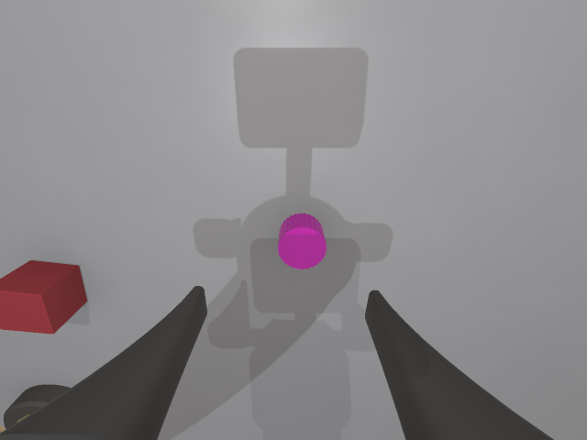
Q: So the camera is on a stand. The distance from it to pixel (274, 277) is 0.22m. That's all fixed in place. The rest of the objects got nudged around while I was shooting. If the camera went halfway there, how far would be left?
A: 0.11m
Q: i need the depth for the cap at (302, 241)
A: 0.179m
